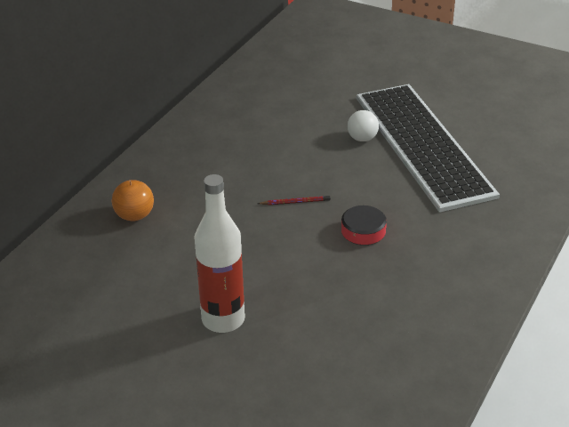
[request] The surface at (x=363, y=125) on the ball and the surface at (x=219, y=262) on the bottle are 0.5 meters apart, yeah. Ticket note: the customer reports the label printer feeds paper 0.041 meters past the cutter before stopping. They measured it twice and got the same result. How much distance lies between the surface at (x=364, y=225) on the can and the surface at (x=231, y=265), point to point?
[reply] Straight line: 0.3 meters.
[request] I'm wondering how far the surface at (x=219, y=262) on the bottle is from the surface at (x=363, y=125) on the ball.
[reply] I get 0.5 meters.
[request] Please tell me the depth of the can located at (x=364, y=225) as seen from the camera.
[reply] The camera is 1.6 meters from the can located at (x=364, y=225).
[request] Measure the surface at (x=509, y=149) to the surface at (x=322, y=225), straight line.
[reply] Straight line: 0.4 meters.
